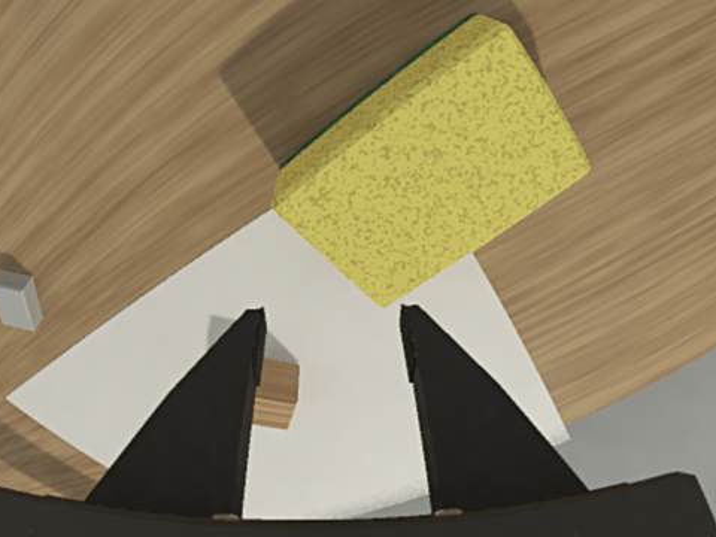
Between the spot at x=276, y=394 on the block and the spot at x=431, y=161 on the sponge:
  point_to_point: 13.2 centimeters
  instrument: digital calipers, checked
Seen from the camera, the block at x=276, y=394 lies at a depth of 21.1 centimeters.
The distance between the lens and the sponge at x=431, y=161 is 13.6 centimeters.
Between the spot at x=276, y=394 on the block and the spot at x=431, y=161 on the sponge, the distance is 13.2 centimeters.
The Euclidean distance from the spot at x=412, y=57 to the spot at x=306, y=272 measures 9.8 centimeters.
